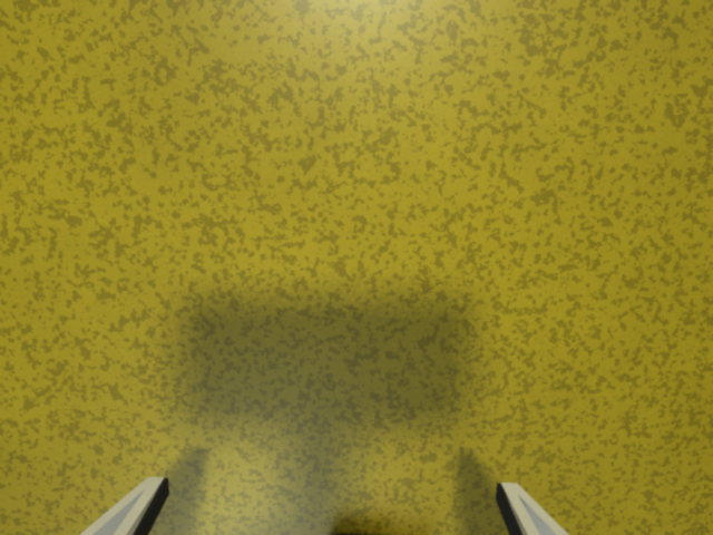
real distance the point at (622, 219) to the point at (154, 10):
12.9 cm
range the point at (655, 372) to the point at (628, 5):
10.1 cm
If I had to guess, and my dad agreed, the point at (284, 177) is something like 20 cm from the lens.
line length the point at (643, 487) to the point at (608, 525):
1.7 cm
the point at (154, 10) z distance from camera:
13 cm
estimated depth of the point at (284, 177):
14.2 cm
